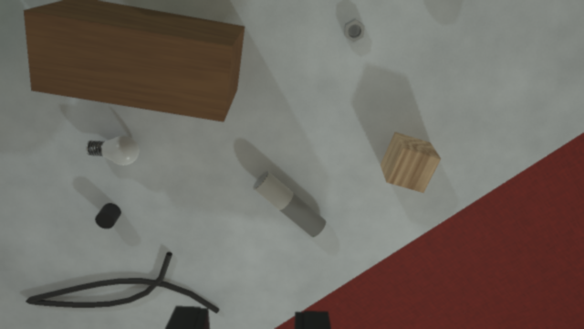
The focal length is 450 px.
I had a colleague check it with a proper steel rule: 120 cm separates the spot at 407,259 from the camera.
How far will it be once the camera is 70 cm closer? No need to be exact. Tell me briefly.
That comes to 50 cm.

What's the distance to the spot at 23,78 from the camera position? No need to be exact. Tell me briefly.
That's 33 cm.

